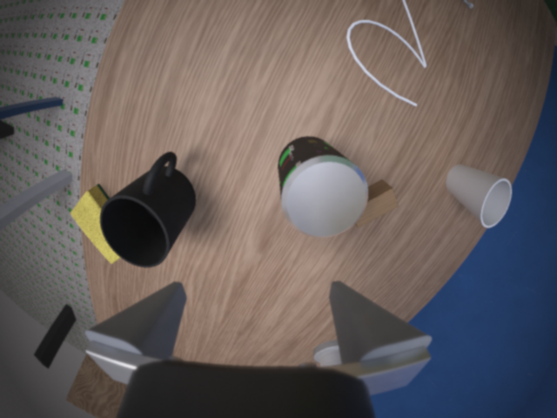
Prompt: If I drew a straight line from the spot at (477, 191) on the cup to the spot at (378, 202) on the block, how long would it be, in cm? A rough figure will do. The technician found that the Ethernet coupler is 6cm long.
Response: 14

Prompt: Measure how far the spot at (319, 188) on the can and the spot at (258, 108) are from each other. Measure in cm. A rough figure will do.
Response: 13

